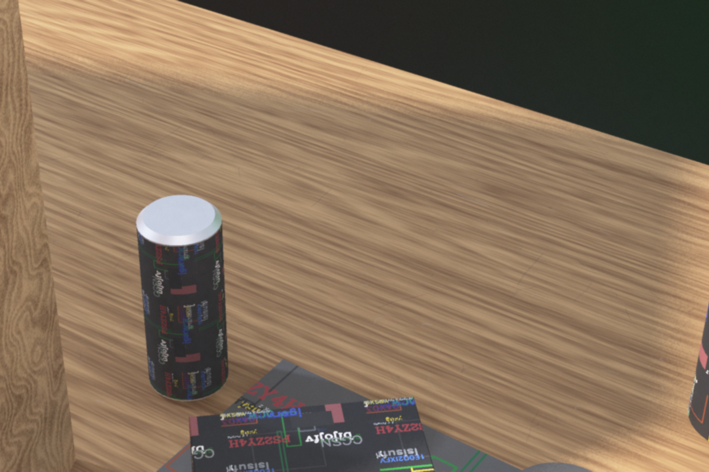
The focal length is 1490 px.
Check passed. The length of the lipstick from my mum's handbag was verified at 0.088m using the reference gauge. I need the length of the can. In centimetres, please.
13.9 cm

